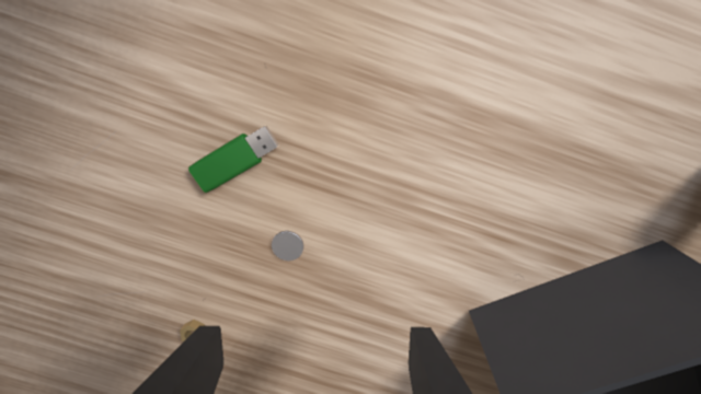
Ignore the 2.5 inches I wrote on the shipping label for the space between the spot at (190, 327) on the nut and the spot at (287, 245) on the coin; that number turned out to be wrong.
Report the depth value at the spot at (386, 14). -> about 7.2 inches
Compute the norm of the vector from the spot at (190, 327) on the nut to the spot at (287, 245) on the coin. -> about 3.2 inches
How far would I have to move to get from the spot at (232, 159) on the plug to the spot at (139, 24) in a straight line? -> about 3 inches
